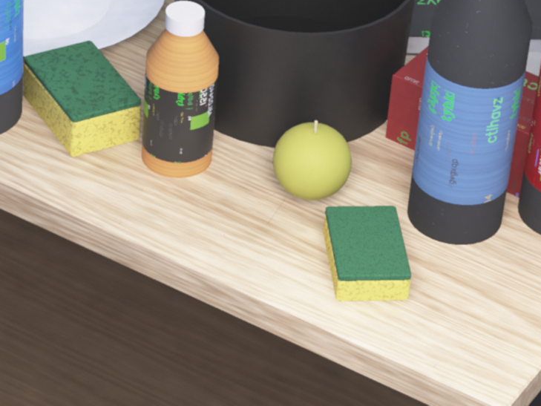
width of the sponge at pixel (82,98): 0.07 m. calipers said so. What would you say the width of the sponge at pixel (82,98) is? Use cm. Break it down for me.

Real size = 7.0 cm (your figure)
Answer: 7.0 cm
